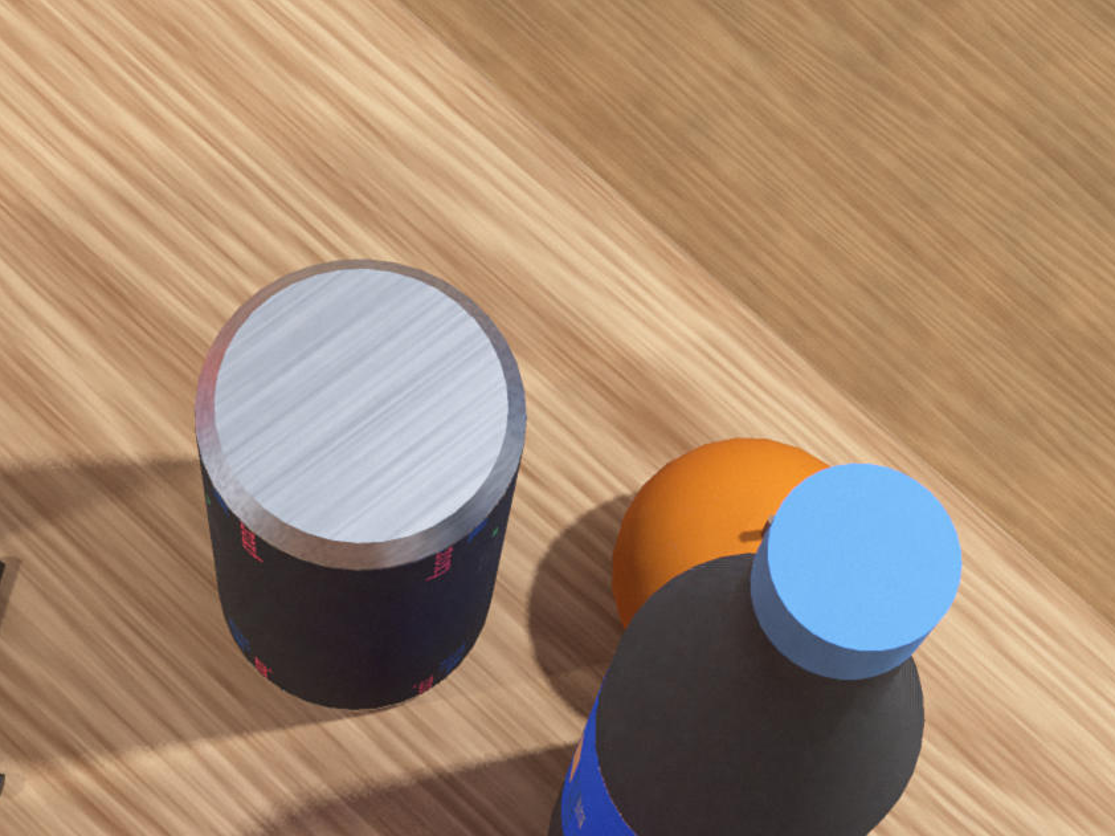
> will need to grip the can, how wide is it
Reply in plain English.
roughly 6.3 centimetres
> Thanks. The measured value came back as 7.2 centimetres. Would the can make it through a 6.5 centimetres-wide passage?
No.
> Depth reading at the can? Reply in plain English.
The depth is 57.1 centimetres.
